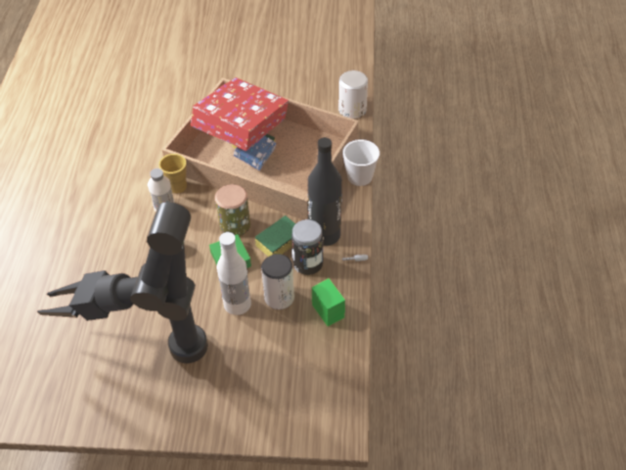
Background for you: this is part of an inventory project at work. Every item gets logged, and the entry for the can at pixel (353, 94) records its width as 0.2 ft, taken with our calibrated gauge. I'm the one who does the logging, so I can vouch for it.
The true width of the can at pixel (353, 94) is 0.2 ft.
